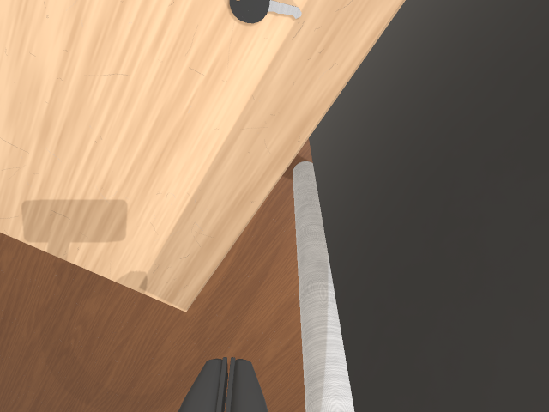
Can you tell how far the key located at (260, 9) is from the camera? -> 25.2 centimeters.
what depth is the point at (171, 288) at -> 38.4 centimeters.
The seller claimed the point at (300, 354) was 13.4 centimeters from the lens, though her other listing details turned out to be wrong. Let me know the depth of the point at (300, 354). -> 183.1 centimeters.
